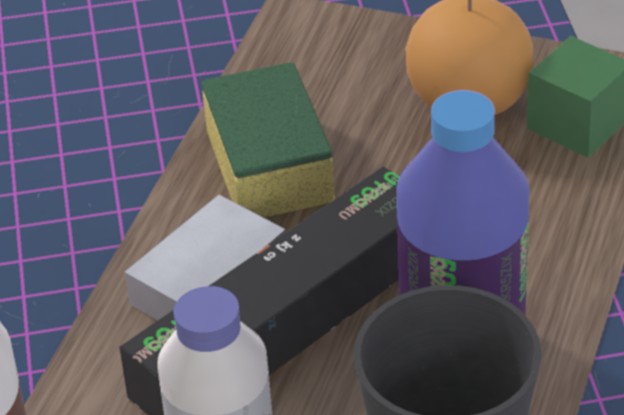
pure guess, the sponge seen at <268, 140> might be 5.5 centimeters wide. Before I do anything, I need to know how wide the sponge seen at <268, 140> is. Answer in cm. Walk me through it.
Distance from the camera: about 113.4 cm
Edge pixels: (215, 152), (322, 128)
Apparent size = sqrt((322 - 215)^2 + (152 - 128)^2) = 110 px
Focal length: about 1990 px
True size = distance from the camera * apparent size / focal length = 113.4 * 110 / 1990 = 6.3 cm
